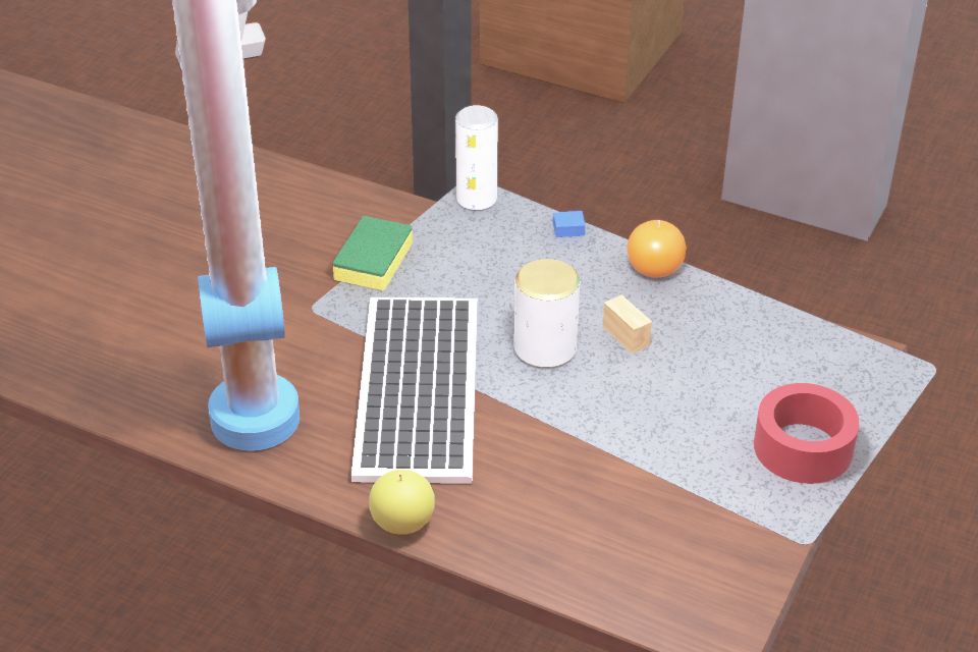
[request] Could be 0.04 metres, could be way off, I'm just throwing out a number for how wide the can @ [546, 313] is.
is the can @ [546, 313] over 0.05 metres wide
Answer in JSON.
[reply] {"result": true}
